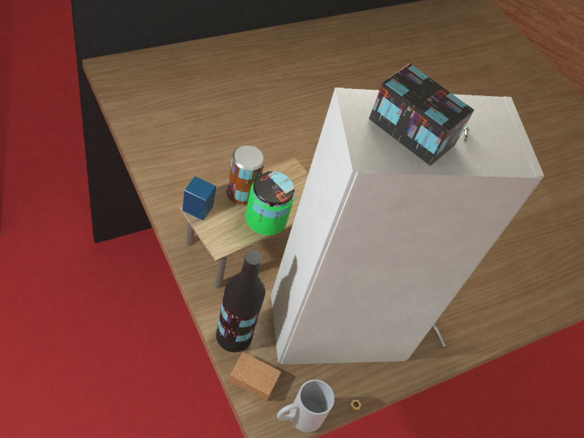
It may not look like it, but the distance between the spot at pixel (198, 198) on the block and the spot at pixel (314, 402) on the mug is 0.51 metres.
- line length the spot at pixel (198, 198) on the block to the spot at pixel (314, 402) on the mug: 0.51 metres
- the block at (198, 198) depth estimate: 1.471 metres
